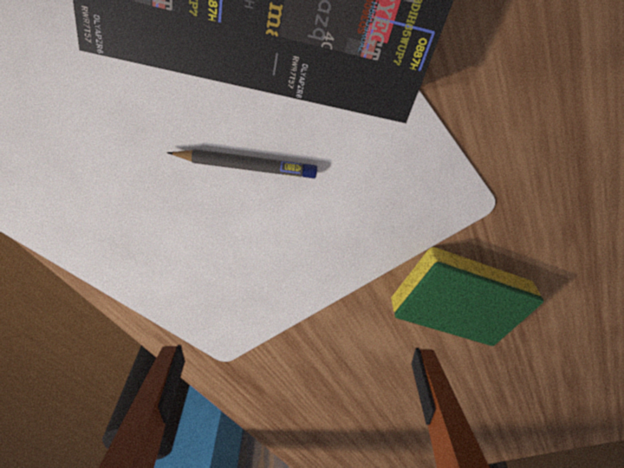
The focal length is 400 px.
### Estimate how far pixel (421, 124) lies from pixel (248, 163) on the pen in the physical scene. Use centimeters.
12.1 cm.

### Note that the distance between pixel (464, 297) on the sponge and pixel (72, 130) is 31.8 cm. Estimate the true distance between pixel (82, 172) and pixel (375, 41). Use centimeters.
22.2 cm.

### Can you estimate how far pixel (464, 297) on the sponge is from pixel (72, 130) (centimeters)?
31.8 cm.

